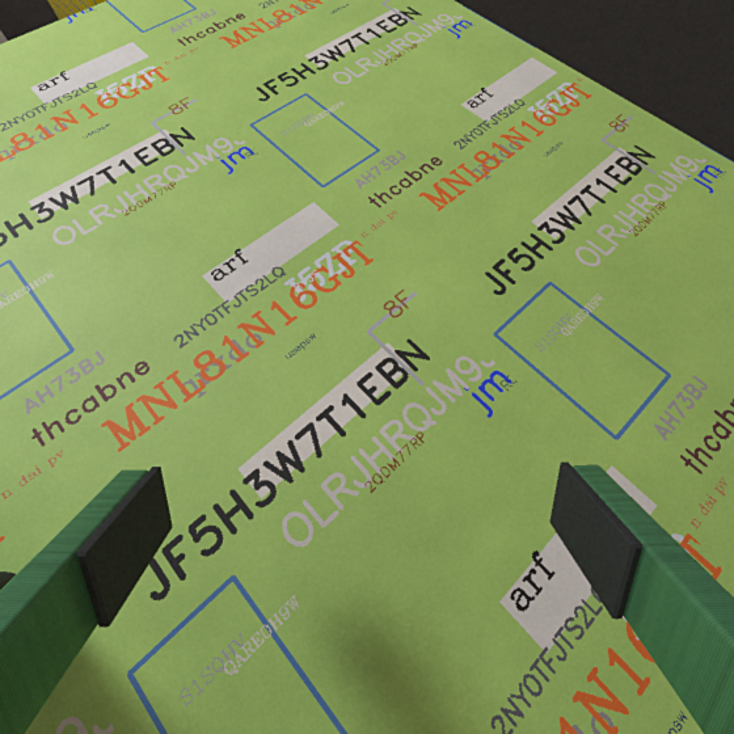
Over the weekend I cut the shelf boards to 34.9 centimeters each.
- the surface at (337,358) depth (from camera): 15 centimeters.
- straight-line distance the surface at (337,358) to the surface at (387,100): 15 centimeters.
